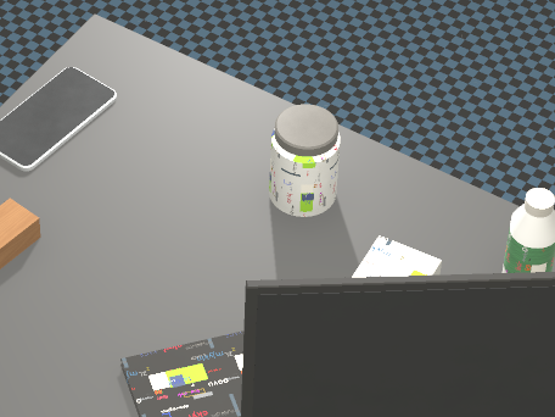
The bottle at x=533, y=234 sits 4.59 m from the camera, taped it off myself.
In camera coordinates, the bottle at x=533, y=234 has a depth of 4.59 m.
